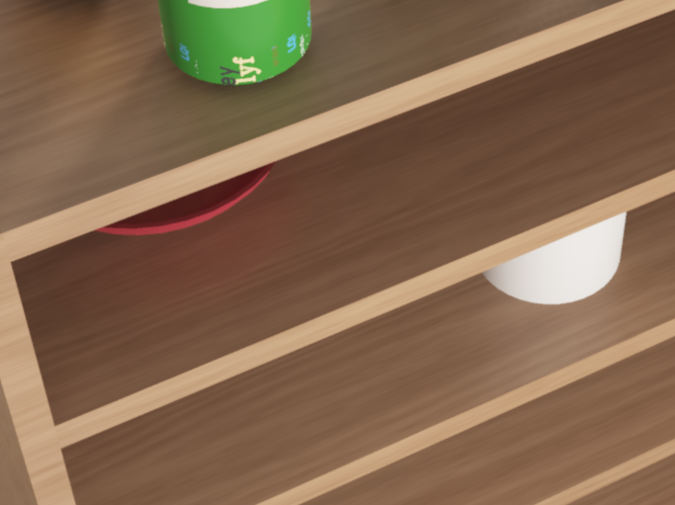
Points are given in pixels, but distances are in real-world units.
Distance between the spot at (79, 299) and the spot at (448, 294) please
Approximately 25.8 centimetres
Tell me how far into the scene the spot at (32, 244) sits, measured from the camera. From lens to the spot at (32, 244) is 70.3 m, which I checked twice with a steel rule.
It looks closer to 70.3 centimetres, so I'd double-check that 70.3 m.
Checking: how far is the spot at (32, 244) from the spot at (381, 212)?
Approximately 22.8 centimetres
